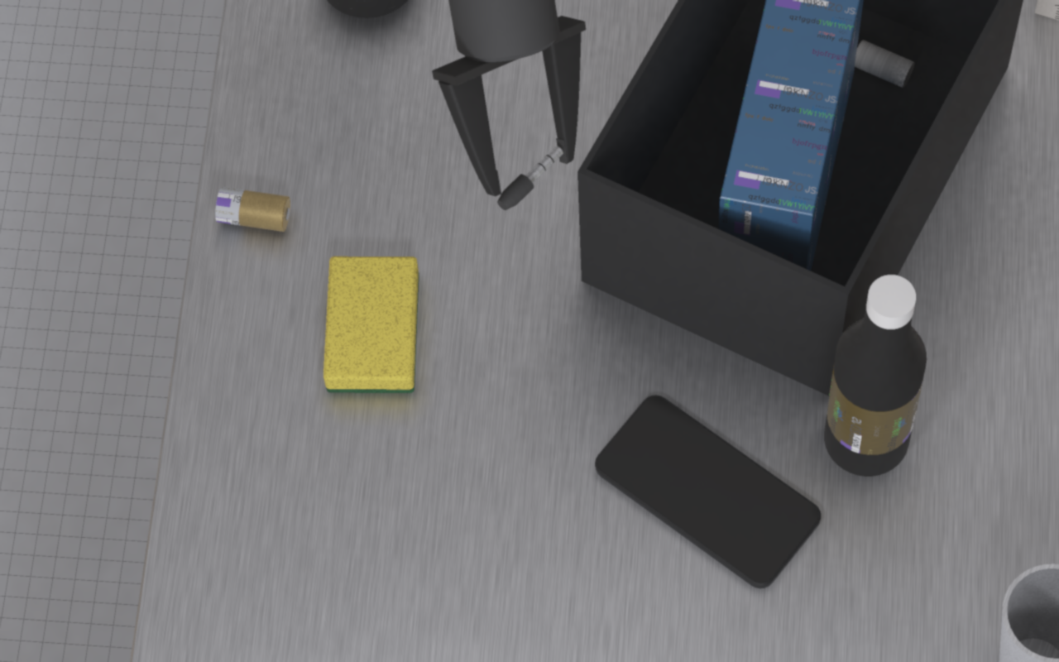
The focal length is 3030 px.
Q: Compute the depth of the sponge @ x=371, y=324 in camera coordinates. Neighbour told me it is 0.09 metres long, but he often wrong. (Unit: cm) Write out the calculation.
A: Actual size ≈ 10.0 cm
Opposite edges: (368, 392), (373, 256)
Apparent size = √((373 − 368)² + (392 − 256)²) = 136 px
Depth = focal length × actual size / apparent size = 3030 × 10.0 / 136 = 222.8 cm
